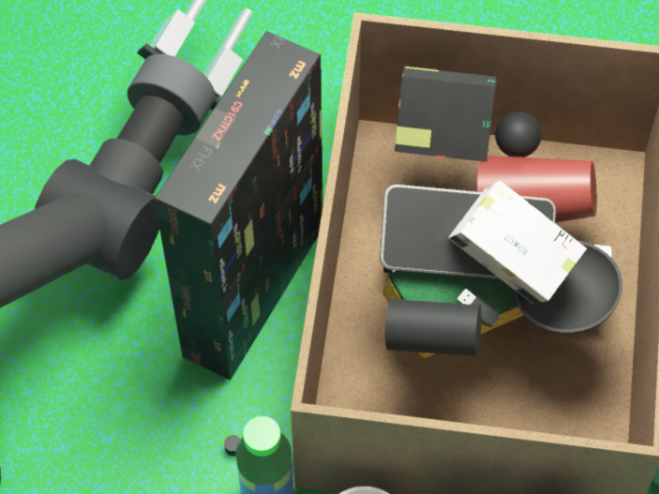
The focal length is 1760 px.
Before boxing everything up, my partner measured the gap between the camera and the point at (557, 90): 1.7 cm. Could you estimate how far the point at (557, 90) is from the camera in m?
1.7 cm can't be right. It looks like about 1.67 meters.

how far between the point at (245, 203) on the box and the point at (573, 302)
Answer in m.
I get 0.32 meters.

